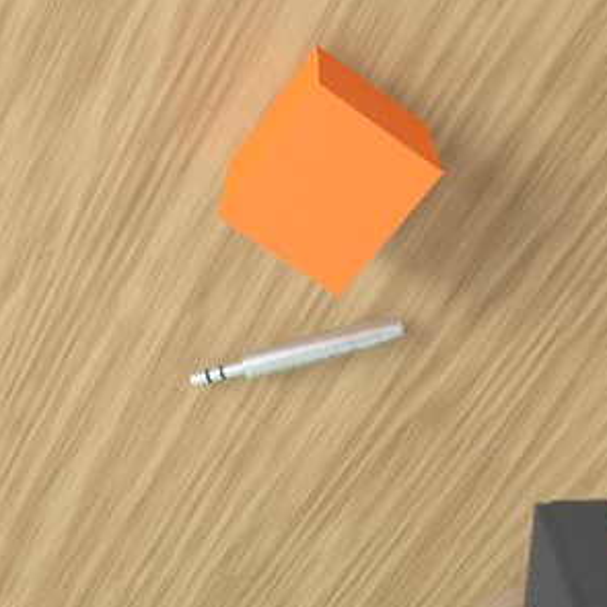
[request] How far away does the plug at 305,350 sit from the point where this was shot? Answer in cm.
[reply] 26.1 centimeters
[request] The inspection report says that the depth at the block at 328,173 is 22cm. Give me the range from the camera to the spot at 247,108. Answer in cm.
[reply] 24.7 centimeters
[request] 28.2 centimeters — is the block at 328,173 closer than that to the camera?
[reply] Yes
